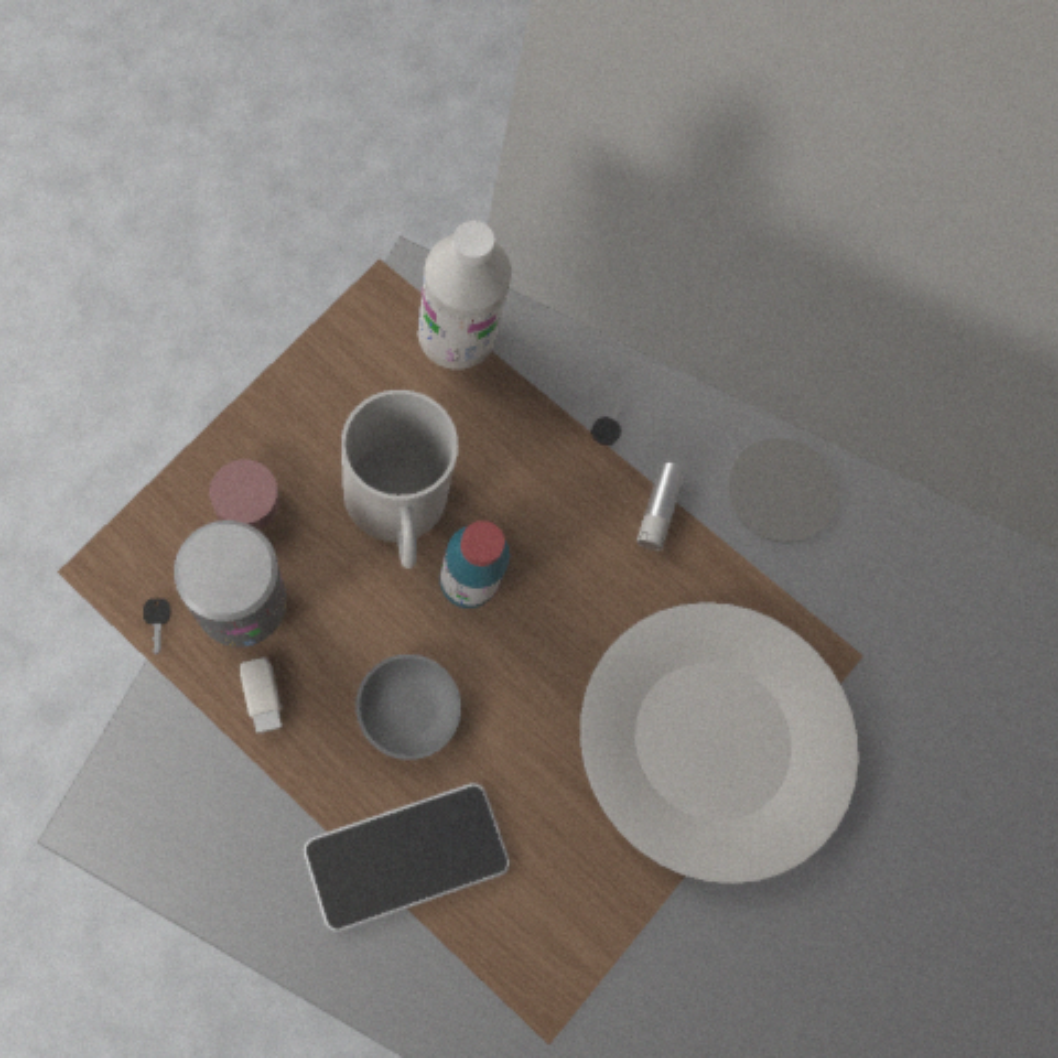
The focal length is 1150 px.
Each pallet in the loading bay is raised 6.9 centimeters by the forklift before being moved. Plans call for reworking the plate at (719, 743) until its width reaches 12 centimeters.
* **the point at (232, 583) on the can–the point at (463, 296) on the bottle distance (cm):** 28
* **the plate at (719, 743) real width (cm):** 21
